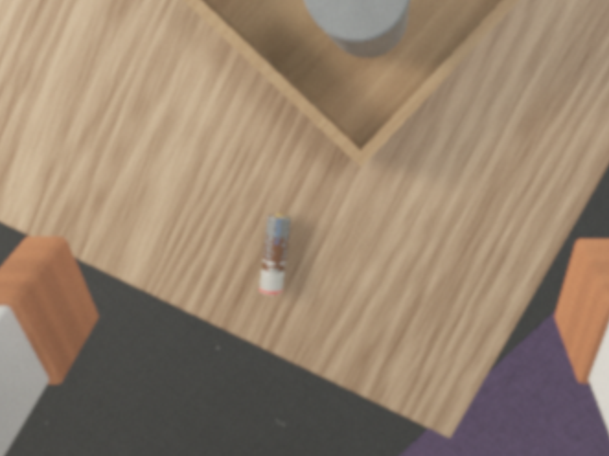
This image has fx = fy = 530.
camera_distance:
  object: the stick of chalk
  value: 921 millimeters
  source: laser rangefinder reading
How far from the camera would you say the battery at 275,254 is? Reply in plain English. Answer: The distance from the camera to the battery at 275,254 is 338 millimeters.
